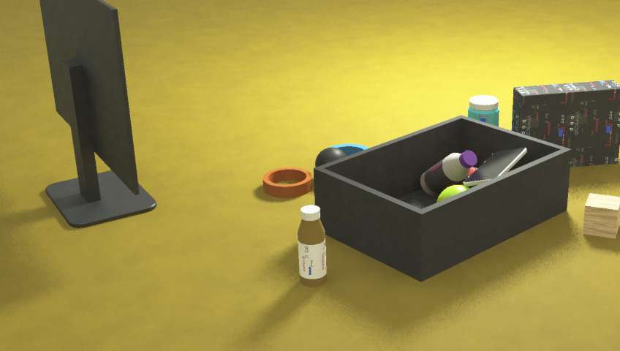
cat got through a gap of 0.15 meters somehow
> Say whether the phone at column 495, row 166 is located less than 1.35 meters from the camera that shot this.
no
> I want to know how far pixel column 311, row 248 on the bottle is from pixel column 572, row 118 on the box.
0.68 meters
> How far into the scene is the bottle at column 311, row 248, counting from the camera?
1.5 meters
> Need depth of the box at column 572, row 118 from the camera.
1.89 meters
